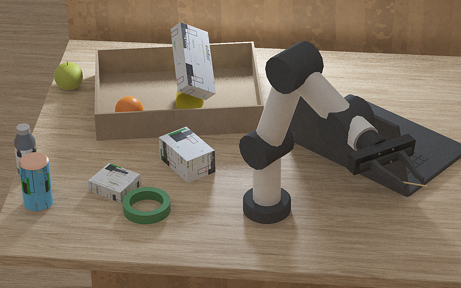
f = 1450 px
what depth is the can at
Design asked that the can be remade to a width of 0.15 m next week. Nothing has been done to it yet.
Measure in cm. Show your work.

Physical span ≈ 6.5 cm
Endpoints: (21, 183), (51, 180)
Span in pixels = √((51 - 21)² + (183 - 180)²) = 30 px
Distance from the camera = focal length · physical span / span in pixels = 1450 · 6.5 / 30 = 314.2 cm
